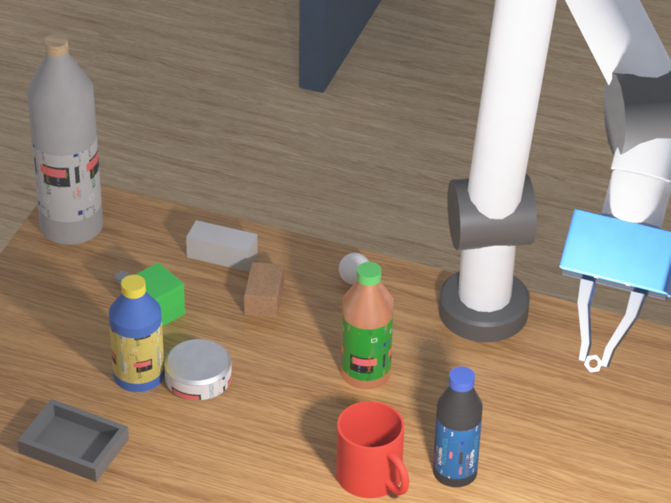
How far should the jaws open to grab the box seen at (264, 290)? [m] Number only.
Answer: 0.05
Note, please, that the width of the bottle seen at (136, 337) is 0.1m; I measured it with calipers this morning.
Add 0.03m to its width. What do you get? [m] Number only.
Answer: 0.13
